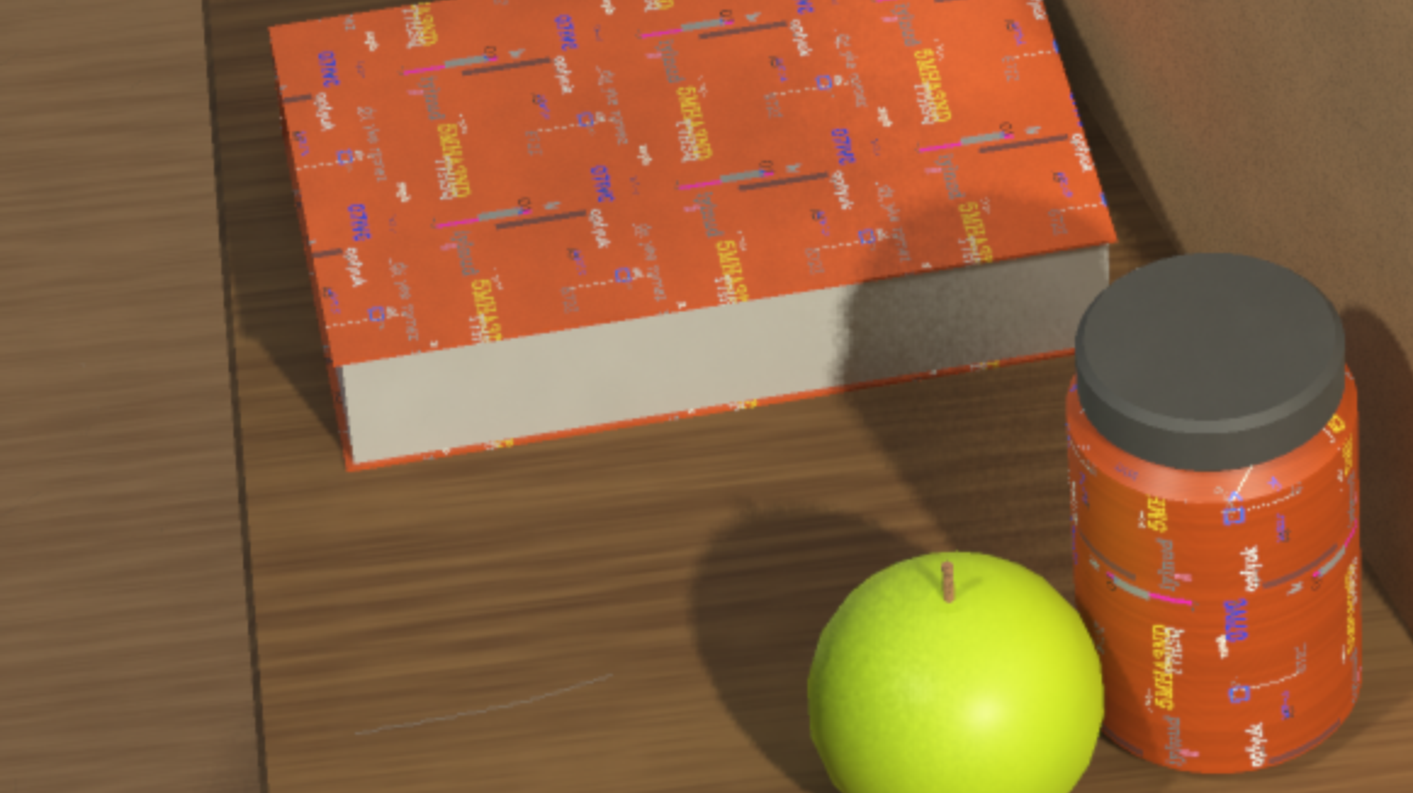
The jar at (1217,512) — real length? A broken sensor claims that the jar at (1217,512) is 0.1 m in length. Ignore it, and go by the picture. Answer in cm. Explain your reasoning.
Distance from the camera ~ 176.4 cm
Edges: (1204, 253), (1227, 771)
Size in pixels = sqrt((1227 - 1204)**2 + (771 - 253)**2) = 519 px
Focal length ~ 7960 px
True size = distance from the camera * size in pixels / focal length = 176.4 * 519 / 7960 = 11.5 cm
